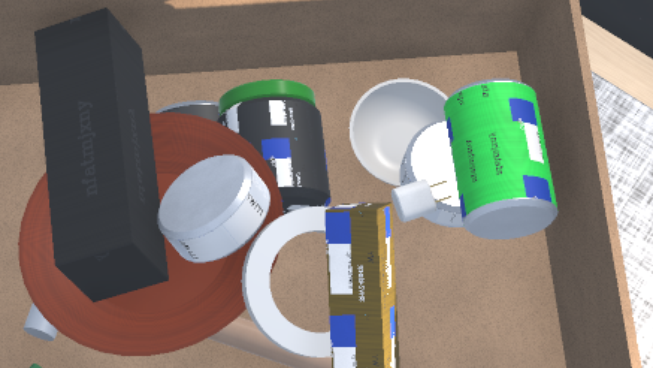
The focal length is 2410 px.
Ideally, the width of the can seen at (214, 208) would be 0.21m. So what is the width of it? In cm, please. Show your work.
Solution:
Distance from the camera: about 182.4 cm
Opposite edges: (171, 242), (256, 175)
Apparent span = sqrt((256 - 171)^2 + (242 - 175)^2) = 108 px
Physical span = distance from the camera * apparent span / focal length = 182.4 * 108 / 2410 = 8.2 cm
